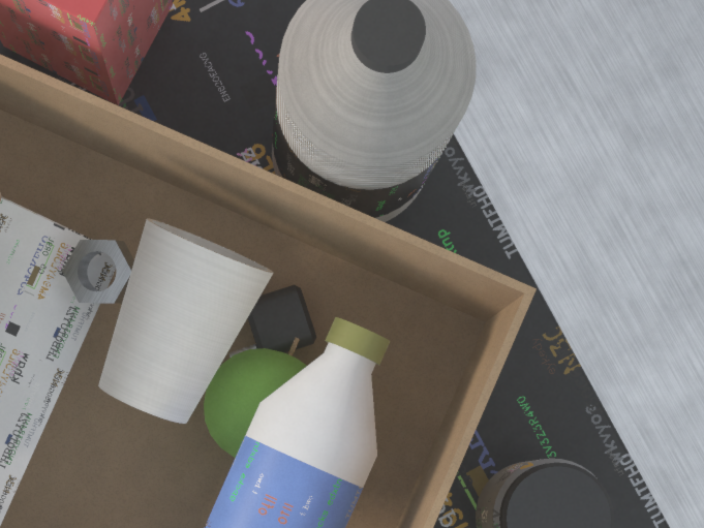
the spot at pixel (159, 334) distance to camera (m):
1.08
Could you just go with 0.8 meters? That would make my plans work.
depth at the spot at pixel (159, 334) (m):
1.08
